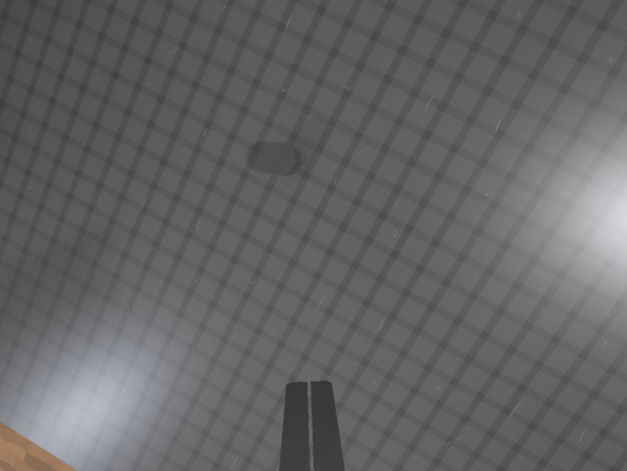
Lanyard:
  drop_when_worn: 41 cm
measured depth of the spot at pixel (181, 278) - 35 cm.
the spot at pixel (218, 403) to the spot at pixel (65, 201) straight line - 23 cm.
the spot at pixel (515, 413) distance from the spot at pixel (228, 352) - 24 cm.
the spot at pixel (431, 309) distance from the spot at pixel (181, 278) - 21 cm.
